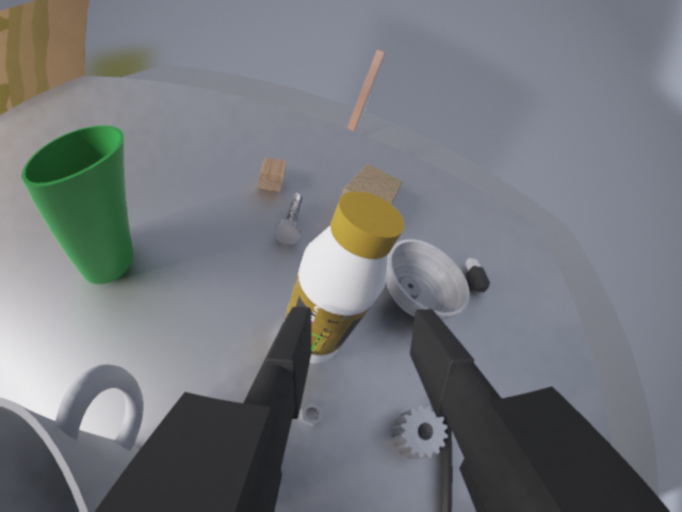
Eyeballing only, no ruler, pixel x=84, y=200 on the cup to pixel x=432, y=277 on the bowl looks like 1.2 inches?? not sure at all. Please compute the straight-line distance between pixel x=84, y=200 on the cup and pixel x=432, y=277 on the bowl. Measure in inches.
around 11.5 inches
